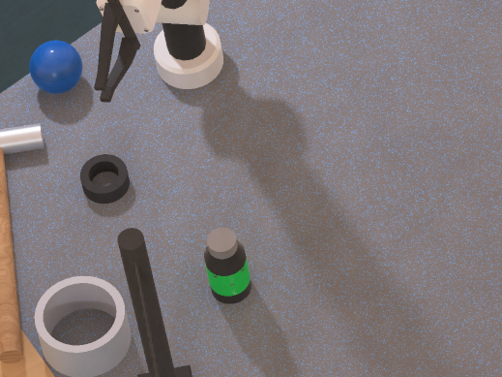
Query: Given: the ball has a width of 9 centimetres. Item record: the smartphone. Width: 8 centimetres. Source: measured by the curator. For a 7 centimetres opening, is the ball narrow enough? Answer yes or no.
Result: no
